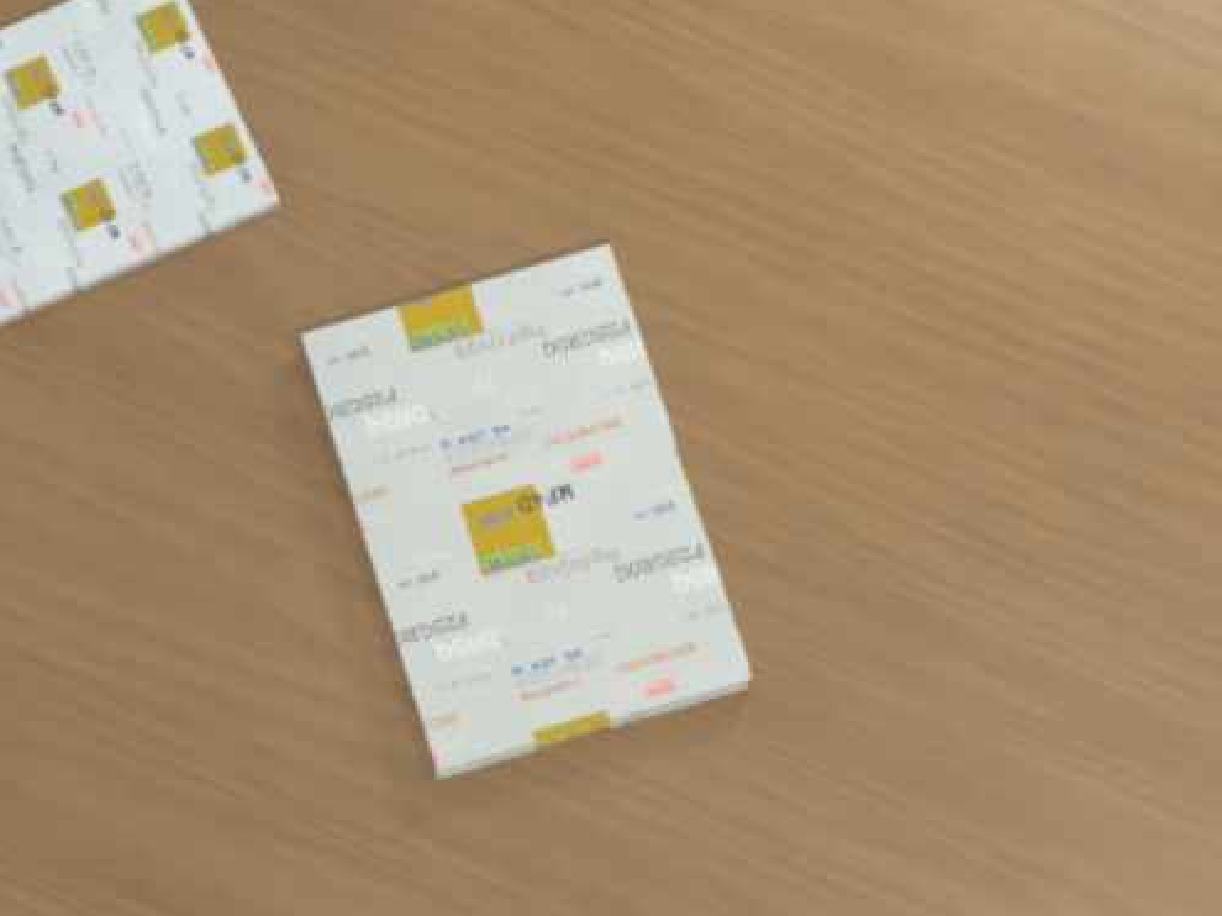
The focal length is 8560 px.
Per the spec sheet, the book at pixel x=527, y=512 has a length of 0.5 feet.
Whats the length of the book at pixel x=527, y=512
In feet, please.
0.5 feet
